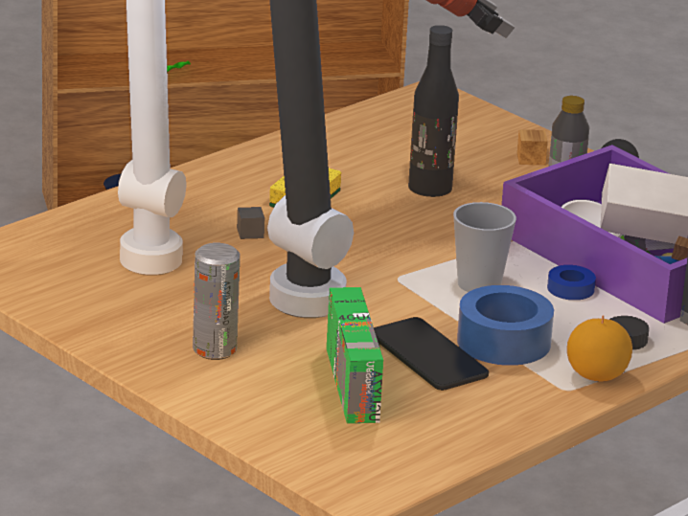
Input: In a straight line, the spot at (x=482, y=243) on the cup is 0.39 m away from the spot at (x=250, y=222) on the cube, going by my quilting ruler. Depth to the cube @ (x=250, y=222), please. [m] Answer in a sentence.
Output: The camera is 4.26 m from the cube @ (x=250, y=222).
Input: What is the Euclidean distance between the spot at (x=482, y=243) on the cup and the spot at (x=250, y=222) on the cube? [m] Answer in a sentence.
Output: I get 0.39 m.
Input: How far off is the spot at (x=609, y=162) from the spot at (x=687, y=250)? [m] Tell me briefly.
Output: Straight line: 0.34 m.
